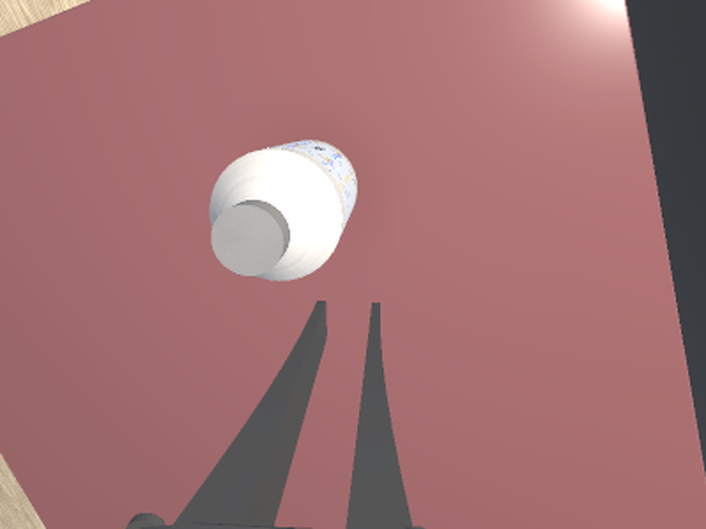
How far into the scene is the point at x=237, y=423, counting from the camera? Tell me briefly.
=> The point at x=237, y=423 sits about 0.409 m away.
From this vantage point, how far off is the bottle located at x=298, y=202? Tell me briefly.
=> 0.213 m.
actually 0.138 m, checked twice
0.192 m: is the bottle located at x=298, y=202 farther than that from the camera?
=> no
